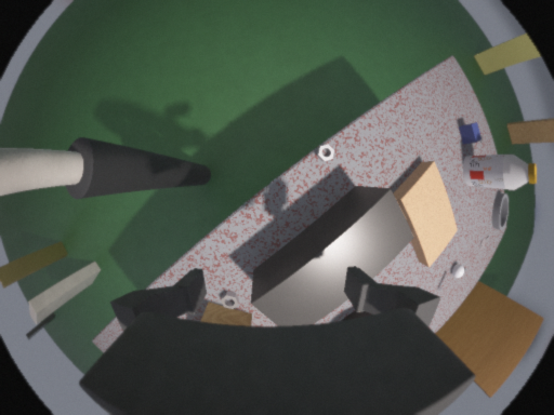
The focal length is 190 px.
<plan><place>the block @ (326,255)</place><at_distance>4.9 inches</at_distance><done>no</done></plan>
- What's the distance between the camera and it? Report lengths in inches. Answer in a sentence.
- The block @ (326,255) sits 5.6 inches from the camera.
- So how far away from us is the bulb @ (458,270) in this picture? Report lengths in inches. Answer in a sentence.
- The camera sees the bulb @ (458,270) at a depth of 8.8 inches.
